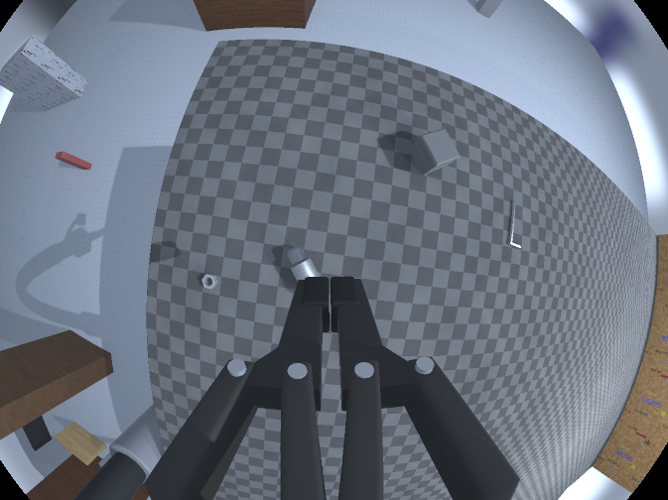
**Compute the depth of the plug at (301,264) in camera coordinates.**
20 centimeters

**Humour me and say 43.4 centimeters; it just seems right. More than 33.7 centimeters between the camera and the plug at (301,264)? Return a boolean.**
False

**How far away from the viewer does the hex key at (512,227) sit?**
23.7 centimeters

